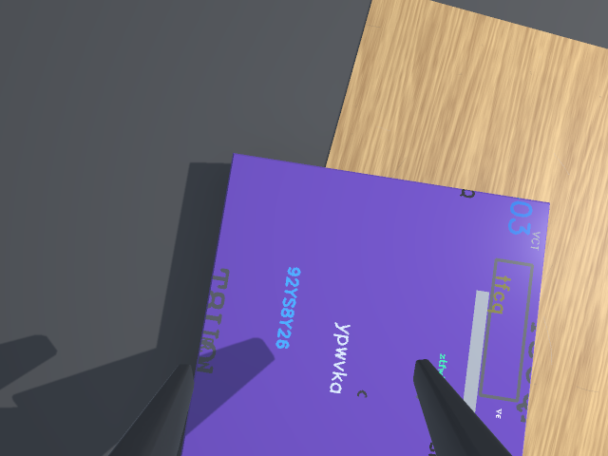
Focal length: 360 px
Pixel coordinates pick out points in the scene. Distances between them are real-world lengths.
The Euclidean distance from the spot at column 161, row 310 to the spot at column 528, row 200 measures 189 mm.
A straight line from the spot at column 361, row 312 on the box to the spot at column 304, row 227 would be 47 mm long.
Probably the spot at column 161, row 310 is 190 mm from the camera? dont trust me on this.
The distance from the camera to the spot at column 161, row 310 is 185 mm.
